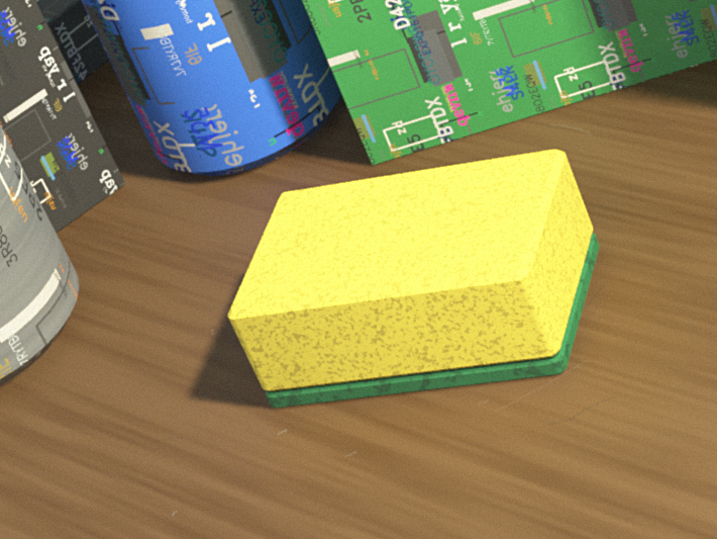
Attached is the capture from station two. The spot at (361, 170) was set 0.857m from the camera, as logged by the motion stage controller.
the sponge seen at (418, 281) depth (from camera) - 0.719m
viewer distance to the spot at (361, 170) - 0.857m
